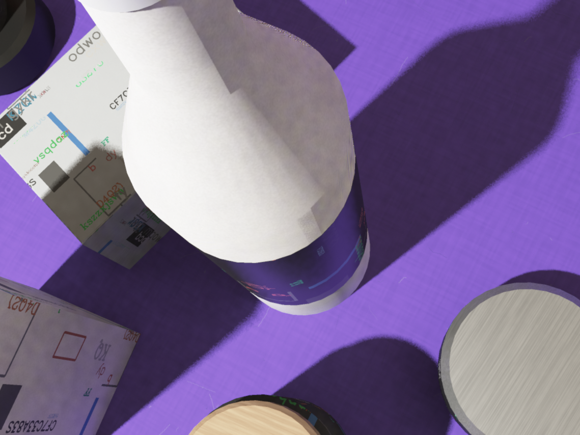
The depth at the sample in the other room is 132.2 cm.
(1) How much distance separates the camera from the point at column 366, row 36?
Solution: 44.6 cm
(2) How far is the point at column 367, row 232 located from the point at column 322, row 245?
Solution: 10.5 cm
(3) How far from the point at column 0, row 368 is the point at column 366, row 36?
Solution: 28.1 cm
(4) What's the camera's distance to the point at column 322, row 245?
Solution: 27.6 cm
